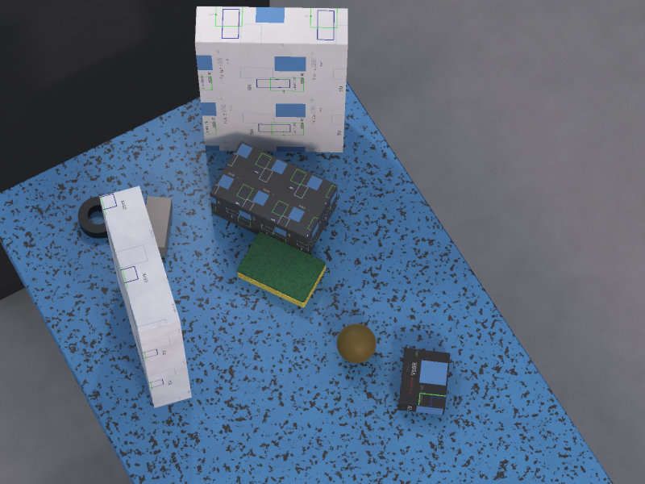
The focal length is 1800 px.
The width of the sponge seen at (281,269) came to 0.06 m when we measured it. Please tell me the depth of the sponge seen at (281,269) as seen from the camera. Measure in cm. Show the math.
True span ≈ 6.0 cm, as given
Edges: (270, 292), (292, 246)
Span in the image = √((292 - 270)² + (292 - 246)²) = 51 px
Depth = focal length · true span / span in the image = 1800 · 6.0 / 51 = 211.8 cm
